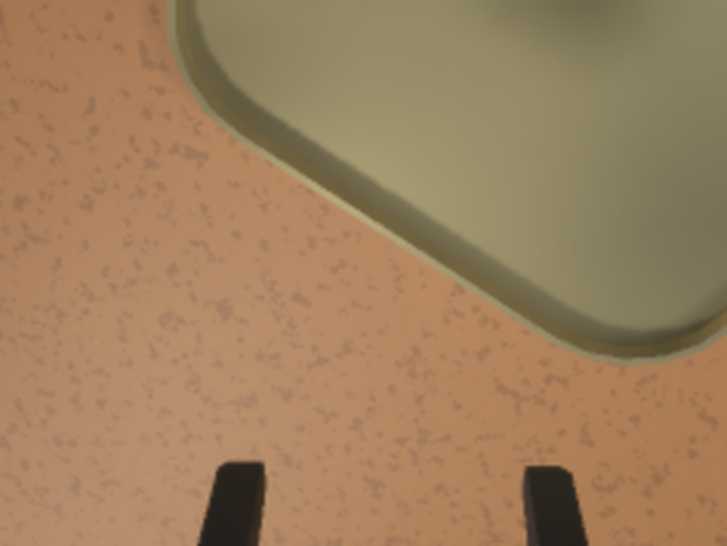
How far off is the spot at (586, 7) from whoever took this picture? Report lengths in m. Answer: 0.232 m
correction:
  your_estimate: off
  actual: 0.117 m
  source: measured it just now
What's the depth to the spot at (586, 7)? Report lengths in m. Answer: 0.117 m
